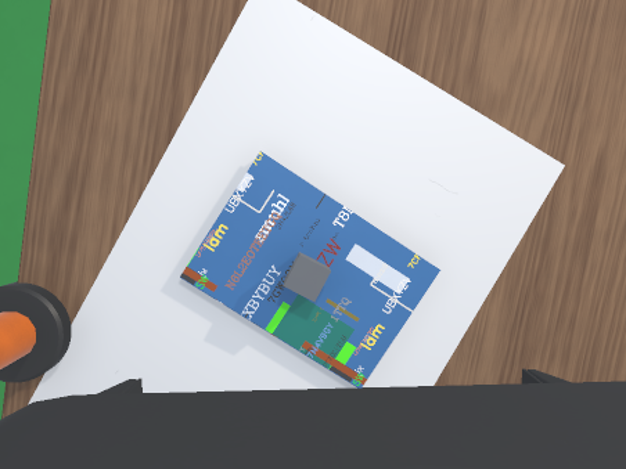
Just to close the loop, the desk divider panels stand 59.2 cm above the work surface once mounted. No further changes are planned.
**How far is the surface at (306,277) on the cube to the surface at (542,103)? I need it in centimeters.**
28 cm

